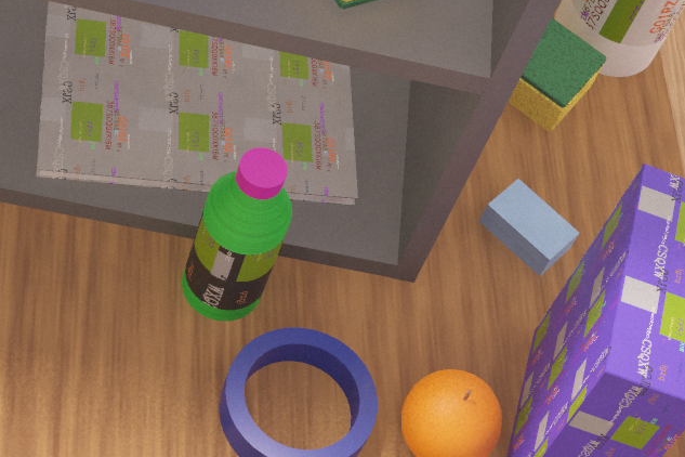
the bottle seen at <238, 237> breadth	5 cm
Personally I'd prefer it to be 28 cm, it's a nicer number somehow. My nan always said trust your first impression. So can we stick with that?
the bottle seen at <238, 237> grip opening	5 cm
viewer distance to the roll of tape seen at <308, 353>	115 cm
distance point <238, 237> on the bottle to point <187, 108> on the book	17 cm
